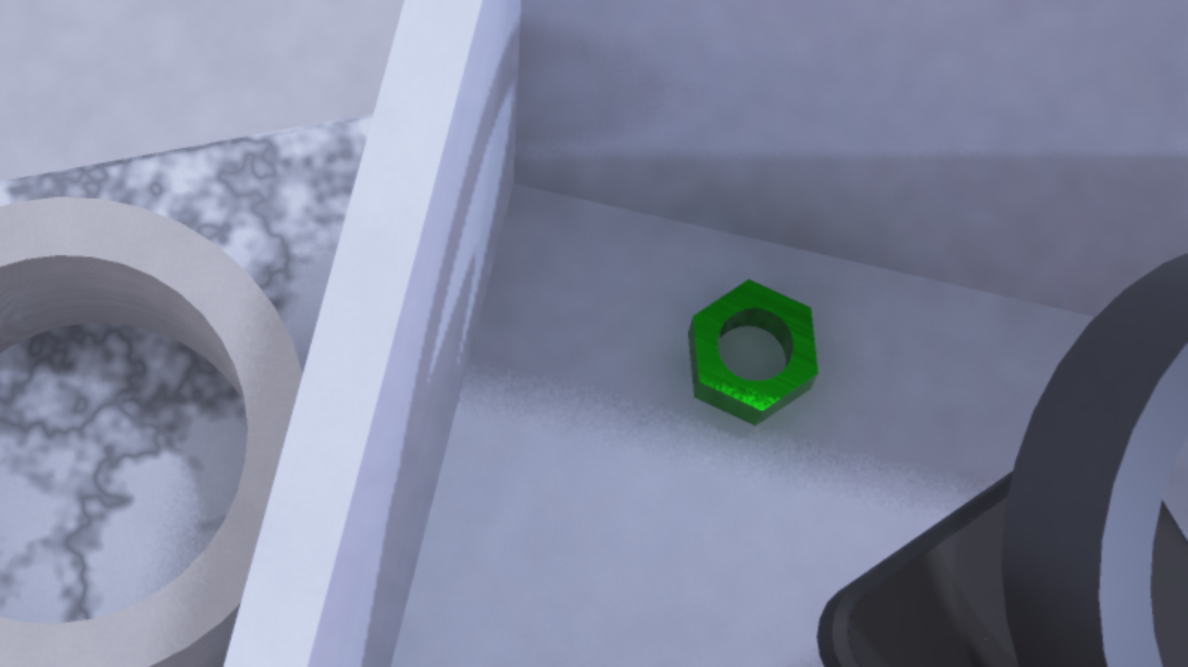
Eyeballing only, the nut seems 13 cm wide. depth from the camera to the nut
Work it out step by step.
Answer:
Physical size ≈ 2.9 cm
Edges: (692, 324), (814, 381)
Size in pixels = sqrt((814 - 692)^2 + (381 - 324)^2) = 135 px
Focal length ≈ 2460 px
Distance = focal length * physical size / size in pixels = 2460 * 2.9 / 135 = 52.8 cm
